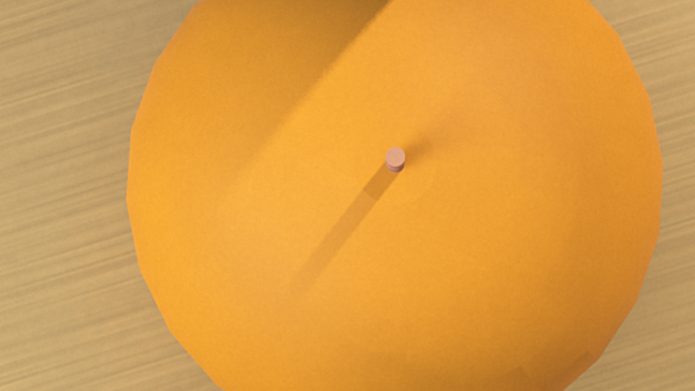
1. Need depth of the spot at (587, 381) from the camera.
Approximately 0.473 m
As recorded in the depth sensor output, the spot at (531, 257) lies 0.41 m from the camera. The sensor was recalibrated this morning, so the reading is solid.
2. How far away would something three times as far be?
1.23 m
